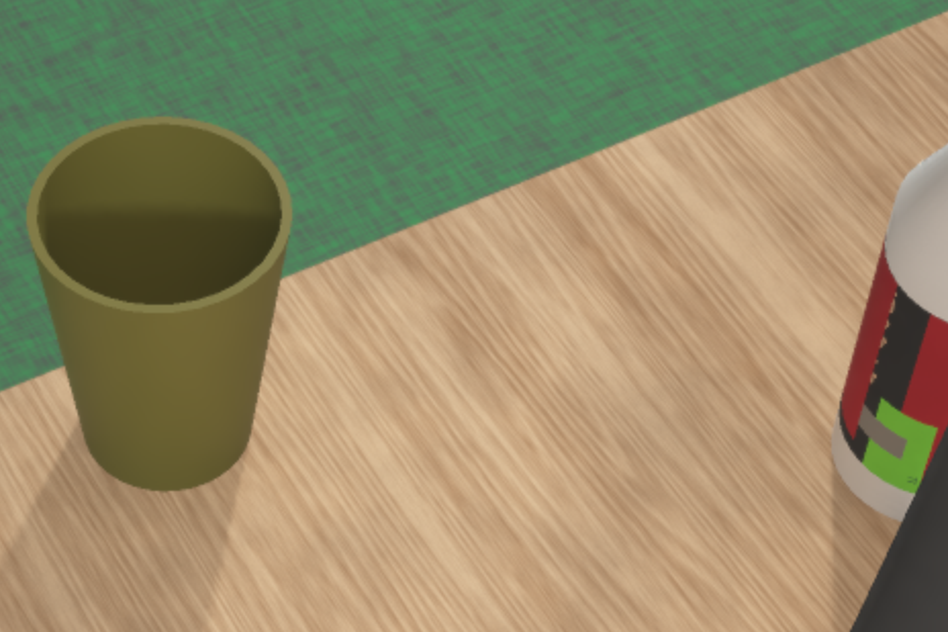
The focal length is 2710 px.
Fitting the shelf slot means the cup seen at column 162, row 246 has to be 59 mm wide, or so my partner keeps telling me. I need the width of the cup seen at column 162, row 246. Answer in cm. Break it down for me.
Depth ≈ 77.3 cm
Endpoints: (55, 332), (280, 271)
Size in pixels = √((280 - 55)² + (332 - 271)²) = 233 px
Real size = depth × size in pixels / focal length = 77.3 × 233 / 2710 = 6.6 cm
